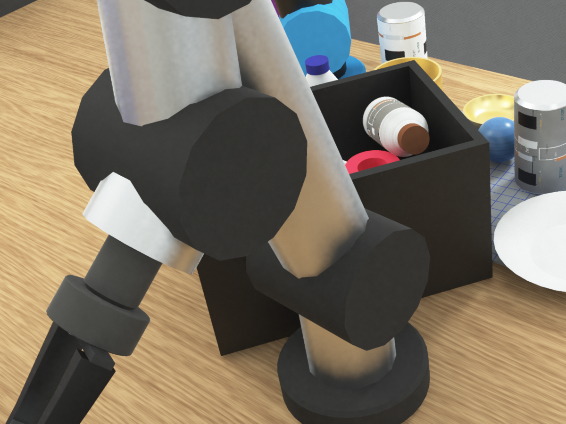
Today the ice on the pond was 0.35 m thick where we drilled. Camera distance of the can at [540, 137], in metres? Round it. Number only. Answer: 1.01
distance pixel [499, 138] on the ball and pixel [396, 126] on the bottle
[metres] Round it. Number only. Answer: 0.22
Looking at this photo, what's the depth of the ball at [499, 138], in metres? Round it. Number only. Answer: 1.09
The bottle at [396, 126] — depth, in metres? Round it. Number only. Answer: 0.92
